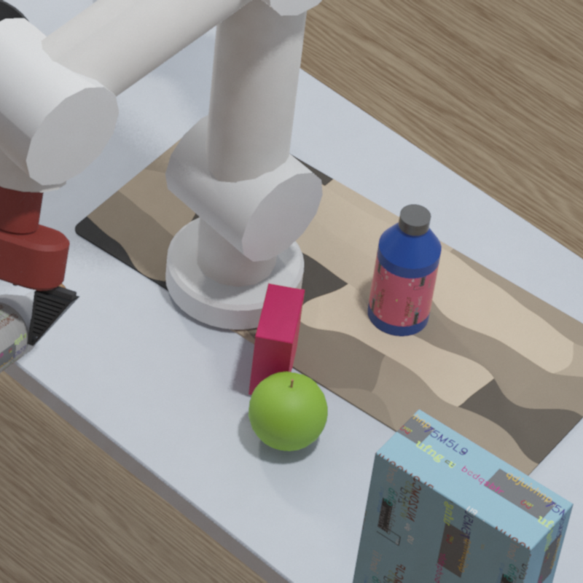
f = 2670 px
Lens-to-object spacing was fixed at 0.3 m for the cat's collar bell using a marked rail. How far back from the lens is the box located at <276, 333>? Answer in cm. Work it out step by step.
Physical span ≈ 8.6 cm
Edge pixels: (271, 374), (283, 286)
Apparent span = √((283 - 271)² + (374 - 286)²) = 89 px
Distance = focal length · physical span / apparent span = 2670 · 8.6 / 89 = 258.0 cm
